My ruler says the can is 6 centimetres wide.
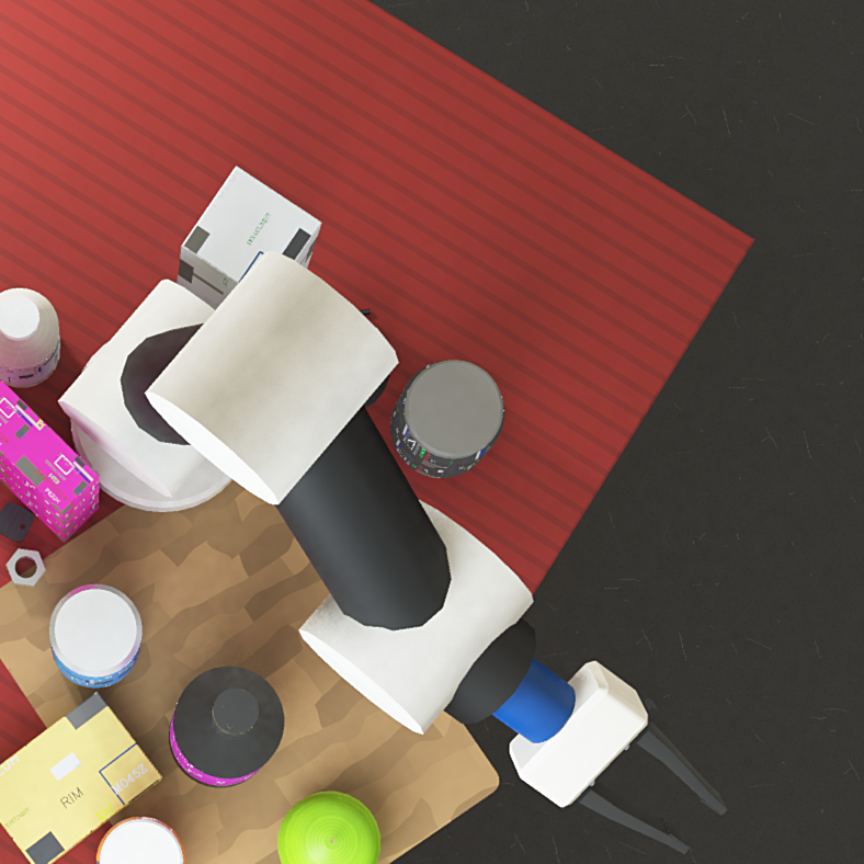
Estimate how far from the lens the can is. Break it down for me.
Real span ≈ 6.0 cm, as given
Endpoints: (49, 636), (140, 636)
Span in pixels = 140 - 49 = 91 px
Focal length ≈ 3560 px
Distance from the camera = focal length * real span / span in pixels = 3560 * 6.0 / 91 = 234.7 cm
